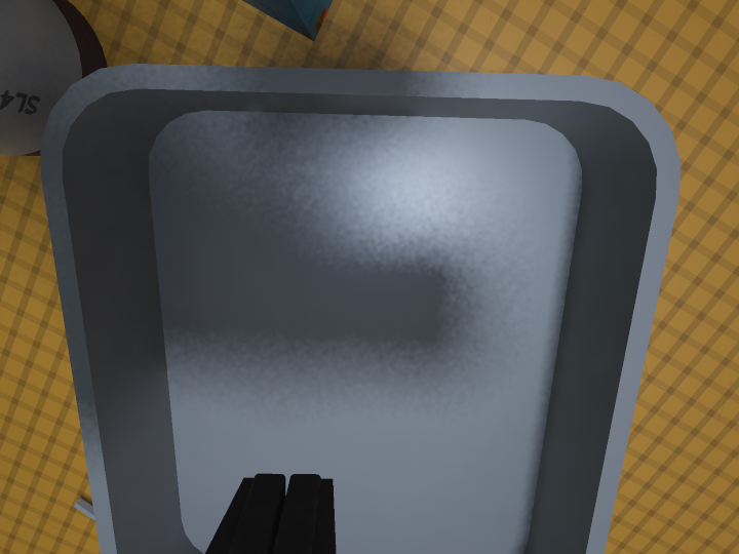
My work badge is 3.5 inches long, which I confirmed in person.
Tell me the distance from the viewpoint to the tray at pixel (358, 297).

6.9 inches

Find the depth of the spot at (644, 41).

5.9 inches

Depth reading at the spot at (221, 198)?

6.6 inches

